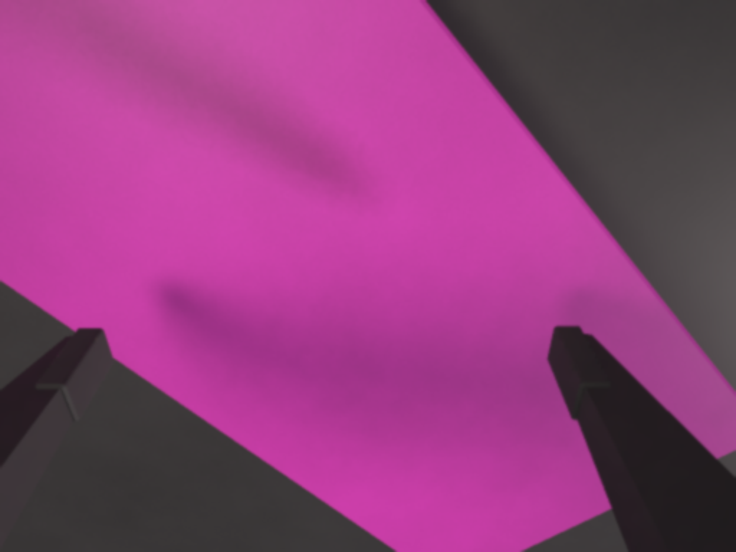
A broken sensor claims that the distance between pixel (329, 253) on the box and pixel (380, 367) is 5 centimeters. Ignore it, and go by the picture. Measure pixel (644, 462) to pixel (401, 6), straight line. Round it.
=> The direct distance between pixel (644, 462) and pixel (401, 6) works out to 9 centimeters.
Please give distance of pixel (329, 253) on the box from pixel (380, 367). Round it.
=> The segment joining pixel (329, 253) on the box and pixel (380, 367) has a length of 4 centimeters.
